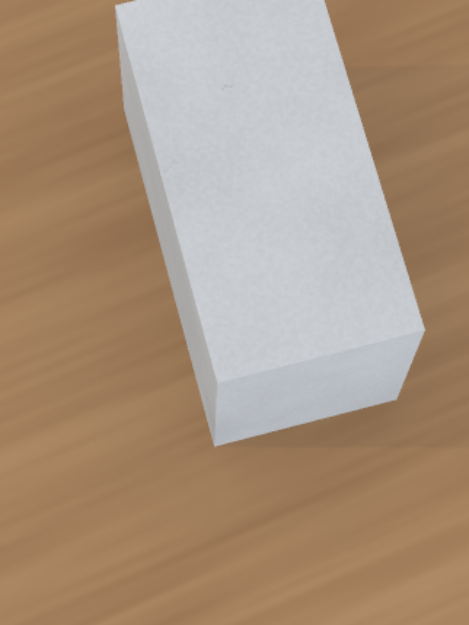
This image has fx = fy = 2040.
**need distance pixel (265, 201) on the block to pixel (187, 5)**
Just about 33 mm.

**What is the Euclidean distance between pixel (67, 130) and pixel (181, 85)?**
Approximately 48 mm.

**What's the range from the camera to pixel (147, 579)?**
Estimated at 325 mm.

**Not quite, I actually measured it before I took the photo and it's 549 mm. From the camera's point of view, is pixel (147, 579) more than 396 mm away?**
Yes

